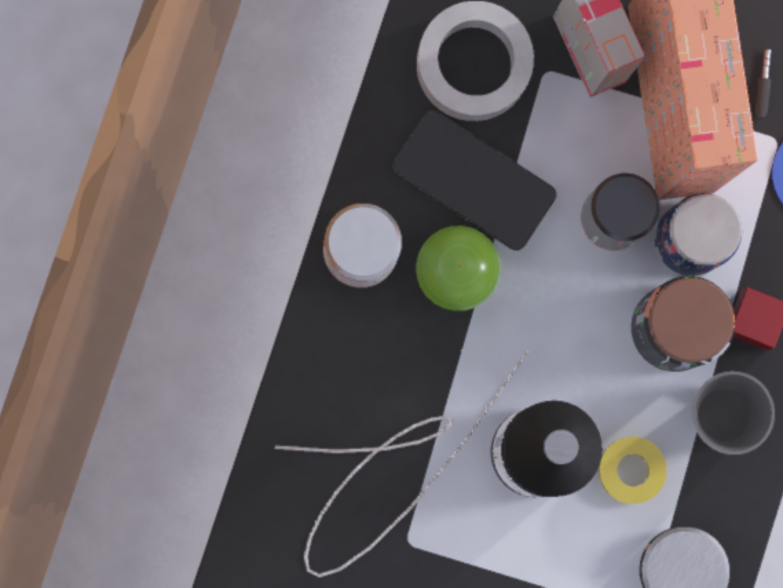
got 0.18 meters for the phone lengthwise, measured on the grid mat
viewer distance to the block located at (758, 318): 3.62 meters
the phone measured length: 0.18 meters
